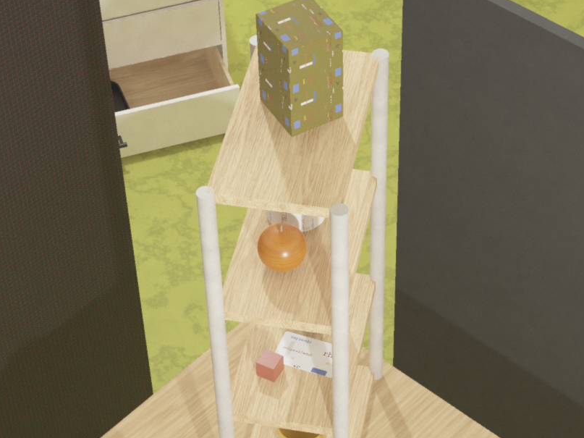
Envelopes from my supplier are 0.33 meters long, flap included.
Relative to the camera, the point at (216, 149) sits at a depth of 3.81 meters.
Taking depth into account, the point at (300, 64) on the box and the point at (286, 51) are 0.03 meters apart.
